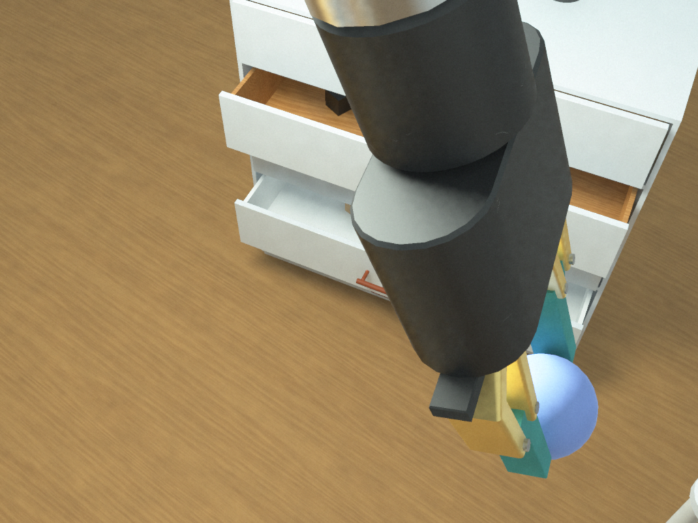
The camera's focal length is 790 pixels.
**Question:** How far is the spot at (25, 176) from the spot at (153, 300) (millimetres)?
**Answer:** Approx. 539 mm.

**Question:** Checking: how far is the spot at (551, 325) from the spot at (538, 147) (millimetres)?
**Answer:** Approx. 115 mm.

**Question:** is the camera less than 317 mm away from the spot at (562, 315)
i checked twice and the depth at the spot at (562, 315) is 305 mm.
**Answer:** Yes.

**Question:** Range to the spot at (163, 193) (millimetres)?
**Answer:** Approx. 1885 mm.

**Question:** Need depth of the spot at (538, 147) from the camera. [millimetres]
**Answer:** Approx. 221 mm.

